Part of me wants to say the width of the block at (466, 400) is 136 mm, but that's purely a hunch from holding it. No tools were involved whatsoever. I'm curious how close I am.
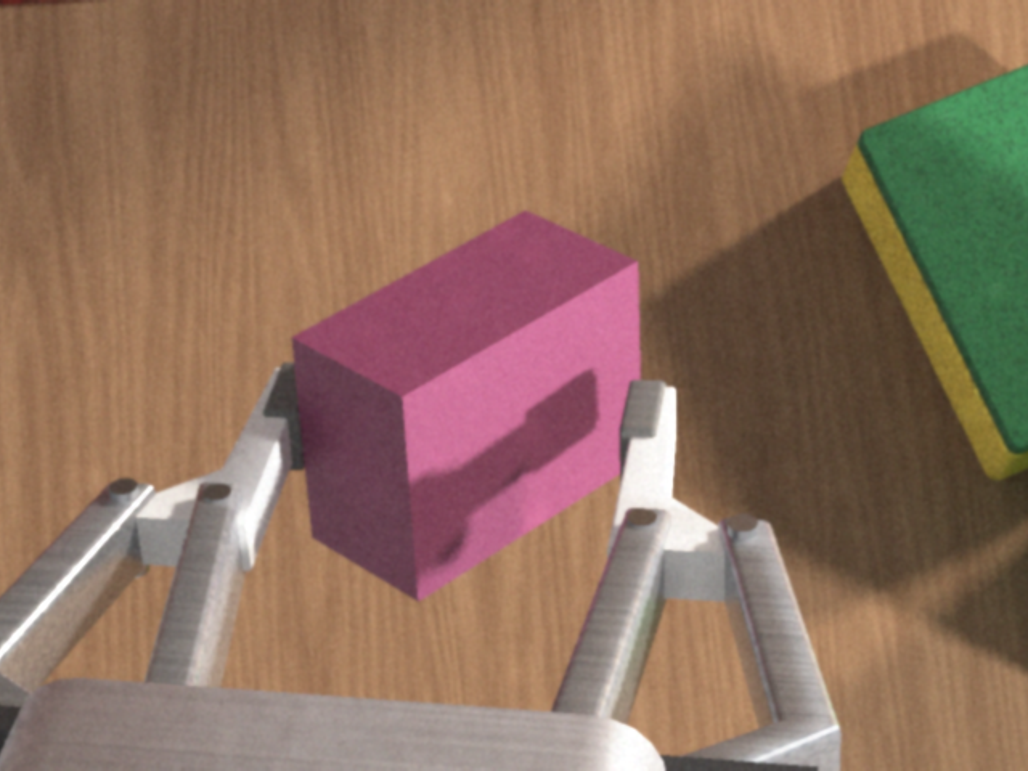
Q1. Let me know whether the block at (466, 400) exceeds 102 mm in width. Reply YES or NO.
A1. NO.

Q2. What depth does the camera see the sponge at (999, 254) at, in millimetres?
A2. It's about 776 mm away.

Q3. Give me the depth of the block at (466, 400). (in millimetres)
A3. Looks like 438 mm.

